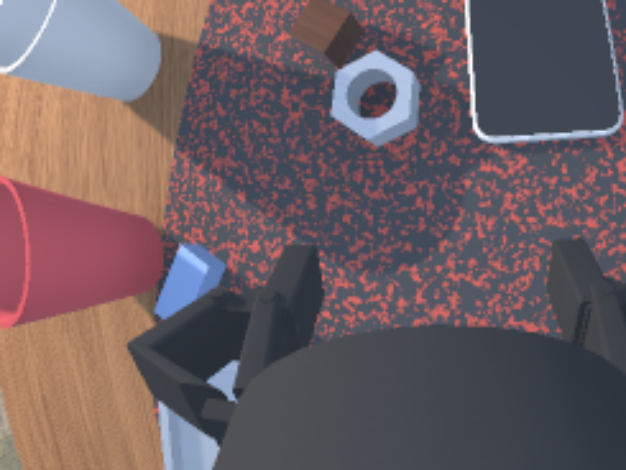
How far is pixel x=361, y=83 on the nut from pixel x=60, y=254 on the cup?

0.17 metres

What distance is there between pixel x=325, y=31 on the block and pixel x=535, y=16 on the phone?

0.106 metres

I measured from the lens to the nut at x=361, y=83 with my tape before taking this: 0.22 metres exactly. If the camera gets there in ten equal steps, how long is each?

0.022 metres

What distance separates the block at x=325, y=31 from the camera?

0.212 metres

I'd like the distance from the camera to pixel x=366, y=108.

0.229 metres

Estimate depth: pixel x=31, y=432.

0.355 metres

